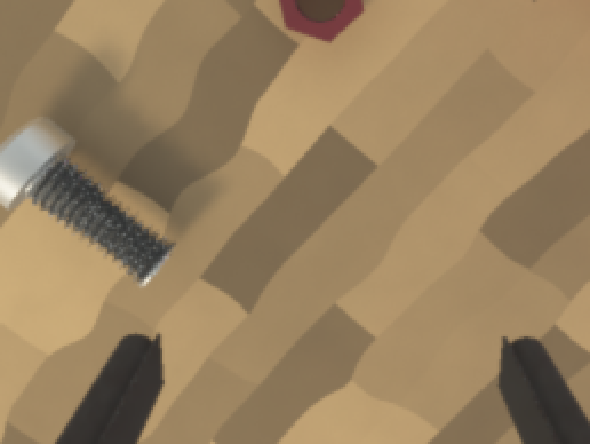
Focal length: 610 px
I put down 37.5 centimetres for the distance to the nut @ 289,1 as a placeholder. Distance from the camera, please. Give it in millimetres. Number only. 188
